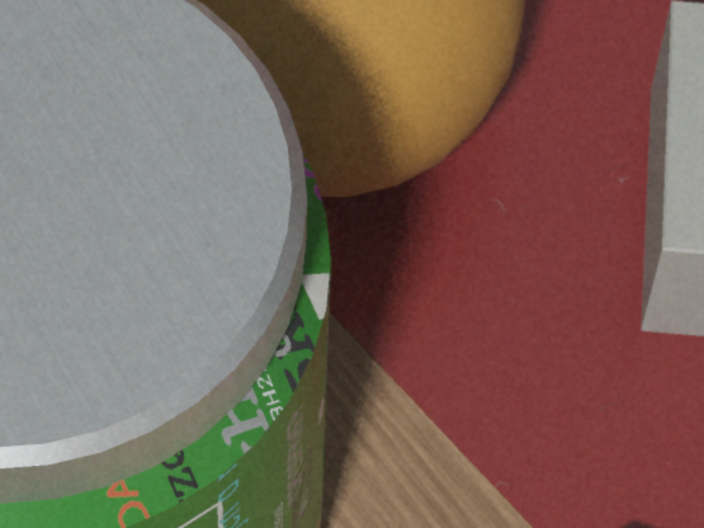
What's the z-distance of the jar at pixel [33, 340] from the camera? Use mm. 345 millimeters, roughly.
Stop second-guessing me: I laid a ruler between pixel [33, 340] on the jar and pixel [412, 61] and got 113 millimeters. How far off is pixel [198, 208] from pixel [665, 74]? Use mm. I get 137 millimeters.
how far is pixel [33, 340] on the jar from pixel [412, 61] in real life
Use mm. I'll go with the given 113 millimeters.
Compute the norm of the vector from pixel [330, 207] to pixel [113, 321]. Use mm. Straight line: 139 millimeters.
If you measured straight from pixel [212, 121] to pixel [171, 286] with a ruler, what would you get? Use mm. 25 millimeters
